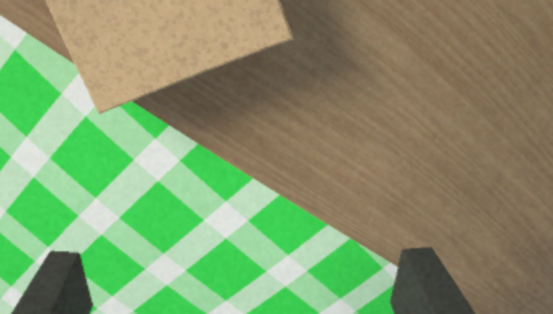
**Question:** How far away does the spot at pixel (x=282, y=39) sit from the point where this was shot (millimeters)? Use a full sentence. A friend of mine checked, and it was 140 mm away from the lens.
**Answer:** The depth at the spot at pixel (x=282, y=39) is 140 mm.

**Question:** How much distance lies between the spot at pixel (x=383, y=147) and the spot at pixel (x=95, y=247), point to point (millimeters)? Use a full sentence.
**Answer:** A straight line from the spot at pixel (x=383, y=147) to the spot at pixel (x=95, y=247) would be 136 mm long.

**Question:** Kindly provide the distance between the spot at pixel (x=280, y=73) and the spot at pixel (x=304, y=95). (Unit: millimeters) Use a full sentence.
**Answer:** Measured in 3D, the distance from the spot at pixel (x=280, y=73) to the spot at pixel (x=304, y=95) is 13 mm.

